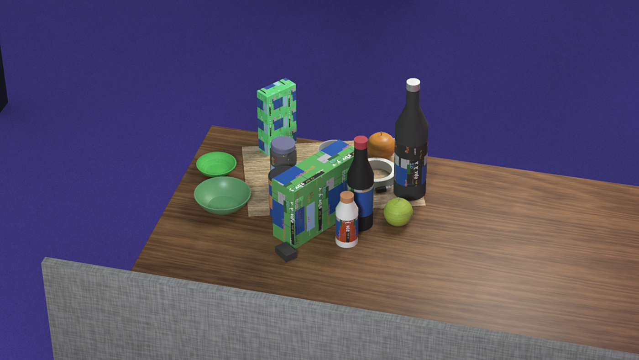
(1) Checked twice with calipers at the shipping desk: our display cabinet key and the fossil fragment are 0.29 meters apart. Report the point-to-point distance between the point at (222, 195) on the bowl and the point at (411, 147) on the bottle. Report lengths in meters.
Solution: 0.46
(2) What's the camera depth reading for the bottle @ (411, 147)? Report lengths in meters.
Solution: 3.73
